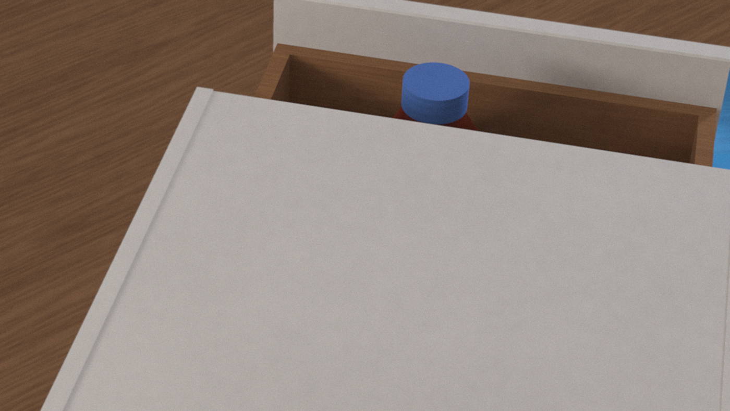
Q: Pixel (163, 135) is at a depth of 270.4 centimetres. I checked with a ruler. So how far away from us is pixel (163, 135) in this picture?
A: 270.4 centimetres
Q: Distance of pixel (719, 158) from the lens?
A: 125.6 centimetres
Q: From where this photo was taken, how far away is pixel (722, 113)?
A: 127.6 centimetres
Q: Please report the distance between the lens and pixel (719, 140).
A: 127 centimetres
